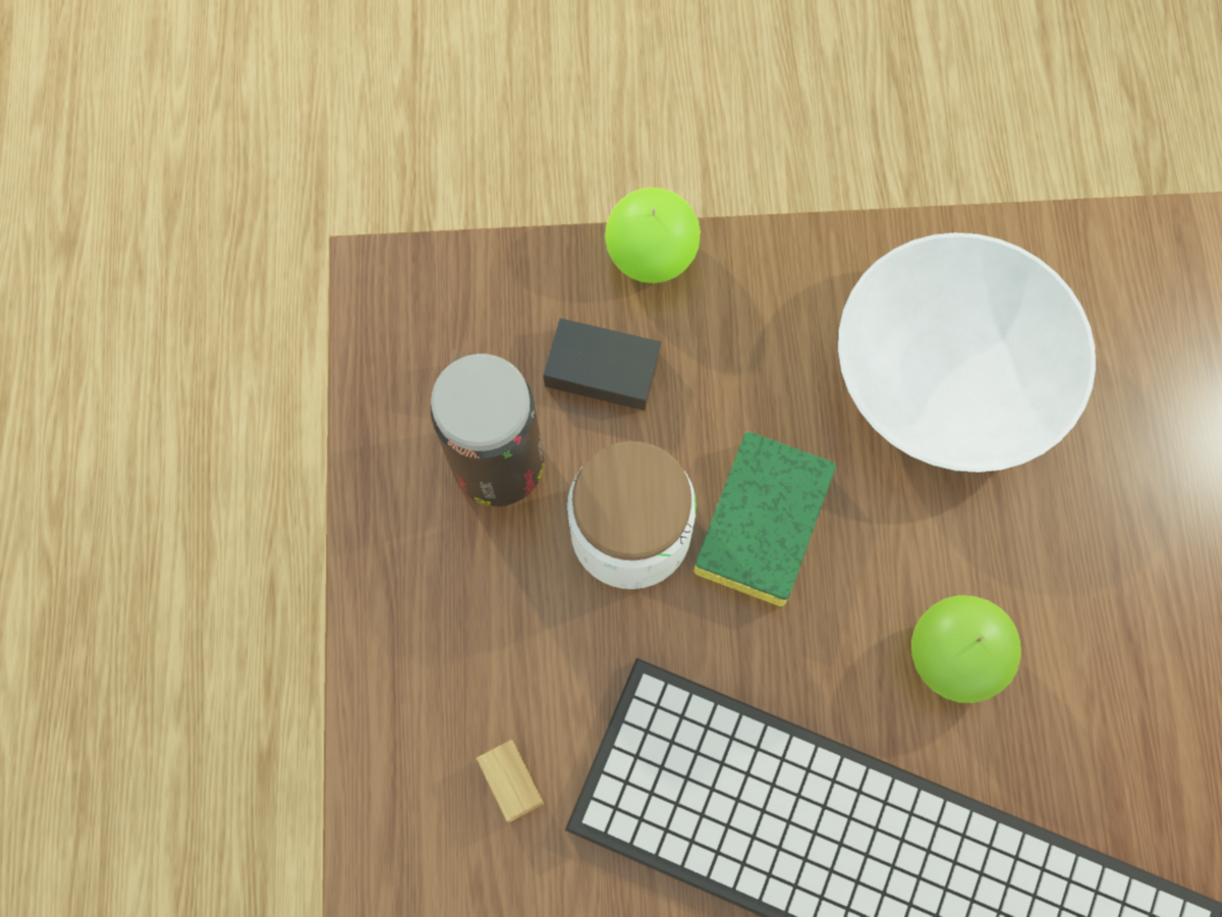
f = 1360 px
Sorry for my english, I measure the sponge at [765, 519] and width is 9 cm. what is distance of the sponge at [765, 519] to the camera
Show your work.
True size ≈ 9.0 cm (given)
Endpoints: (719, 501), (811, 535)
Size in the image = √((811 - 719)² + (535 - 501)²) = 98 px
Depth = focal length · true size / size in the image = 1360 · 9.0 / 98 = 124.9 cm
